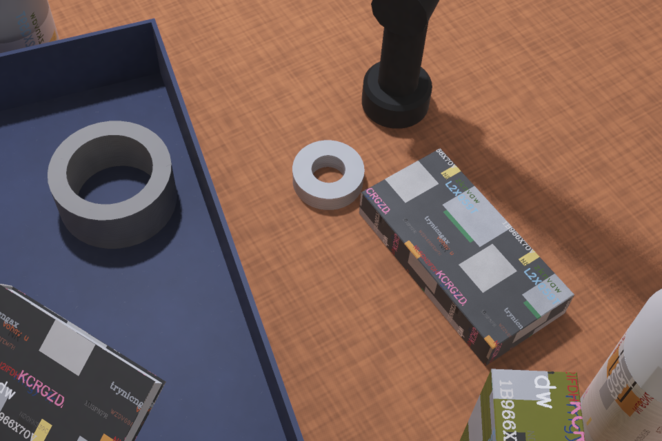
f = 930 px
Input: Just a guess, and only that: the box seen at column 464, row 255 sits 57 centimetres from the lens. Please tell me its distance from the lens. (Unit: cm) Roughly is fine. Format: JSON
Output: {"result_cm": 81}
